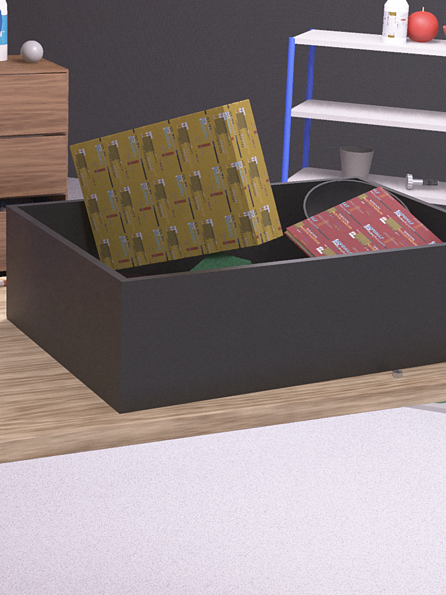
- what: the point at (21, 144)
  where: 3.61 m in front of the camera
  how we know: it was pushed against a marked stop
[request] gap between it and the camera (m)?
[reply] 3.61 m
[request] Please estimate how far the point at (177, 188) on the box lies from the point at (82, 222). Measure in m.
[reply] 0.21 m
